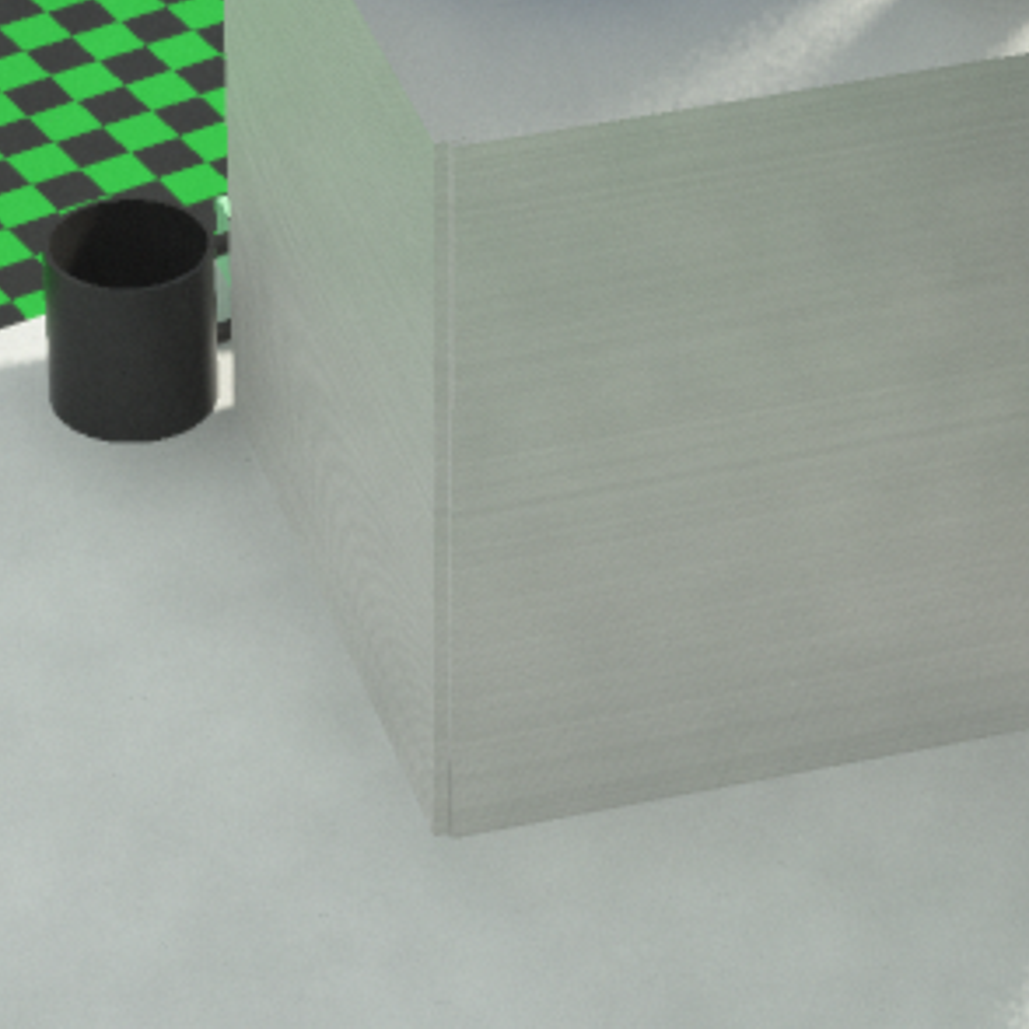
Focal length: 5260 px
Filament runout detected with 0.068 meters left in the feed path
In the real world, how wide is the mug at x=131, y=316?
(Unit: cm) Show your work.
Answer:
Depth ≈ 237.3 cm
Opposite edges: (47, 320), (229, 320)
Size in pixels = 229 - 47 = 182 px
Actual size = depth * size in pixels / focal length = 237.3 * 182 / 5260 = 8.2 cm
